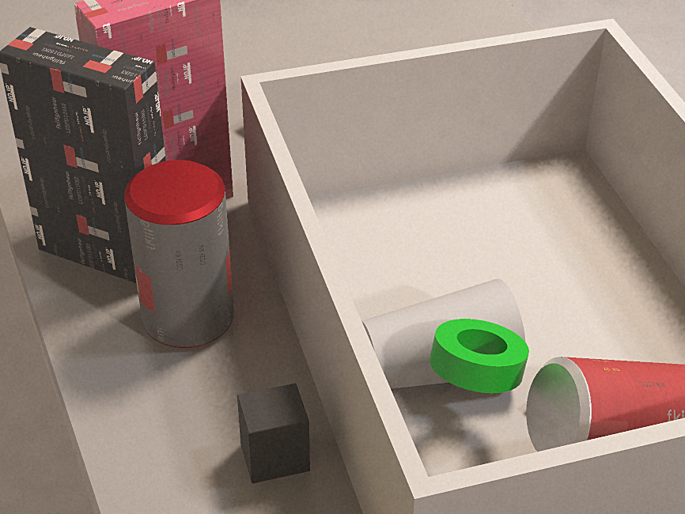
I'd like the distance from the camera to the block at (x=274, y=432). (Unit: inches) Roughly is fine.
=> 30 in
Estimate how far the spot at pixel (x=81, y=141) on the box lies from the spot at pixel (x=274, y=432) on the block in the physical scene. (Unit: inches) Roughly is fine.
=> 10 in
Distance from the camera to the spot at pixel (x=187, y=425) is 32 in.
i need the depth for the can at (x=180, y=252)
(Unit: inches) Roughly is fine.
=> 32 in
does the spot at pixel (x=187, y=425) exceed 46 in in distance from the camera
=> Nope
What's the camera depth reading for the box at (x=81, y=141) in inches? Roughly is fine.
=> 33 in
